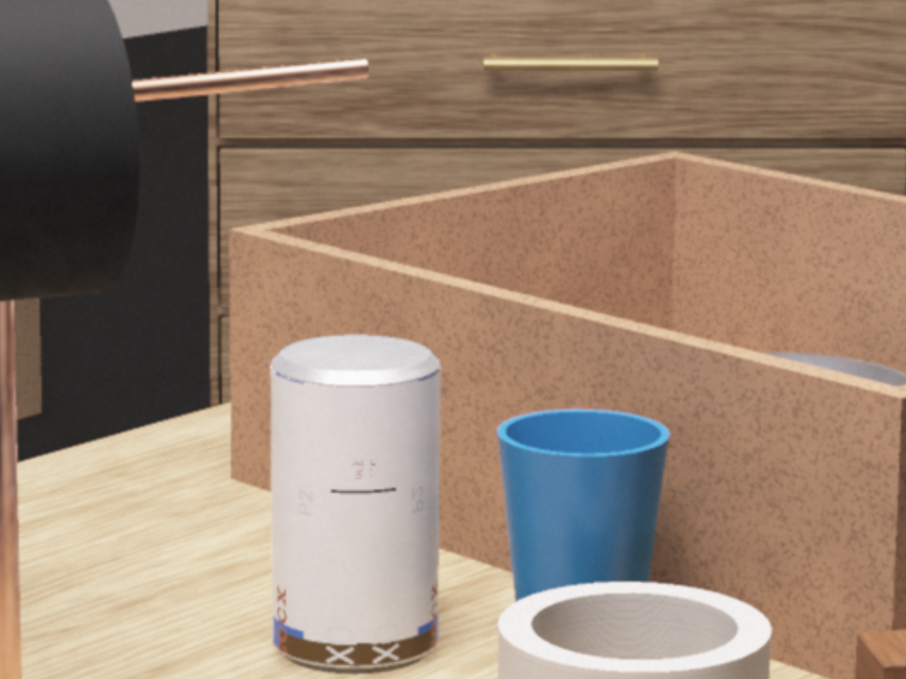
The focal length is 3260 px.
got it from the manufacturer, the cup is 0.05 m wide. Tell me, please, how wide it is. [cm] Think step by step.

Real span ≈ 5.0 cm (given)
There's nothing to calculate: the width is 5.0 cm.
